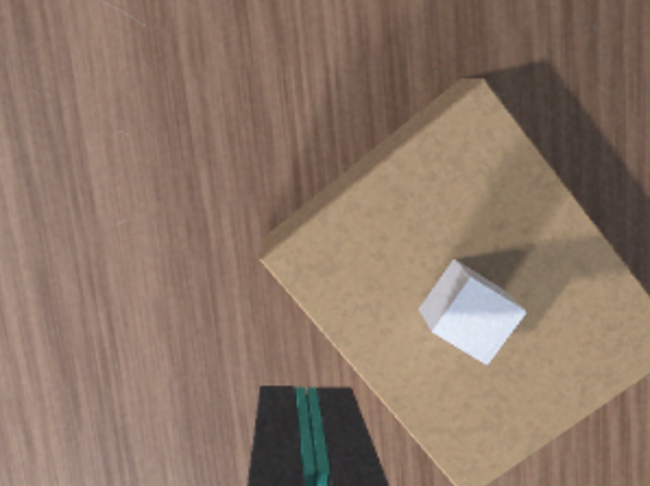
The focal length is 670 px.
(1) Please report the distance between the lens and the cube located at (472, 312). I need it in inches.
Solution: 8.7 inches
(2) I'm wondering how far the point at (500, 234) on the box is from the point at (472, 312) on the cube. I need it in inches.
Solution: 1.3 inches
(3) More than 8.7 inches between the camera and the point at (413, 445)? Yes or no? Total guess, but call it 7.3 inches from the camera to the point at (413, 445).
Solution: yes
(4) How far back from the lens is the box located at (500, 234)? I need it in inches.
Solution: 9.4 inches
